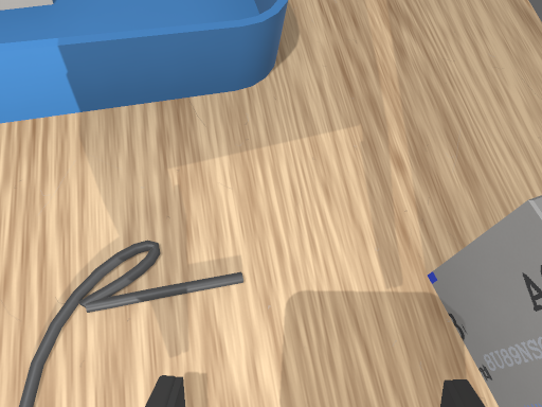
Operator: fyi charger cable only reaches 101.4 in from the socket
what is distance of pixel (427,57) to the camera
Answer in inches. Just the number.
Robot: 10.5
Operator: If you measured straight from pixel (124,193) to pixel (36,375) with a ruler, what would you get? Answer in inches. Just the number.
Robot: 3.1
